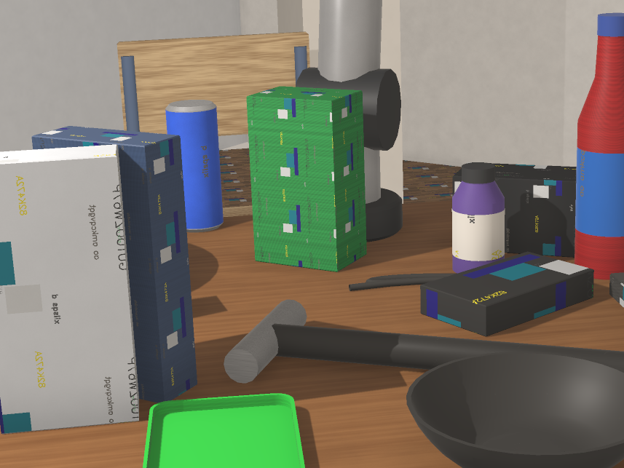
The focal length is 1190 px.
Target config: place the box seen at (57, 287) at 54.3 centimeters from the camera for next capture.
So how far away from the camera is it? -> 77.9 centimeters
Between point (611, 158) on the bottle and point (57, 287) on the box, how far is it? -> 50.3 centimeters
